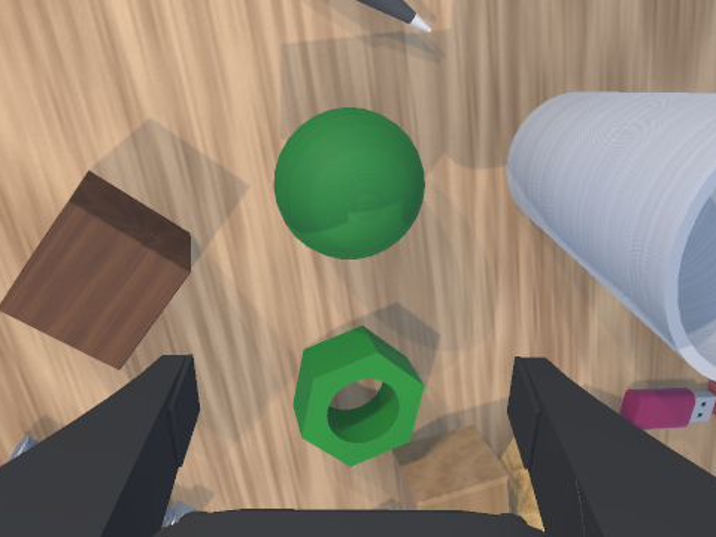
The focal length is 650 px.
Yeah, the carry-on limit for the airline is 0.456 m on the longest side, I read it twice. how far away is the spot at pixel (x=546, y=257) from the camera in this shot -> Approximately 0.236 m.
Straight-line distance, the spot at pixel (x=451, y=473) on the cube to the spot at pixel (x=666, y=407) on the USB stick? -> About 0.098 m, straight-line.
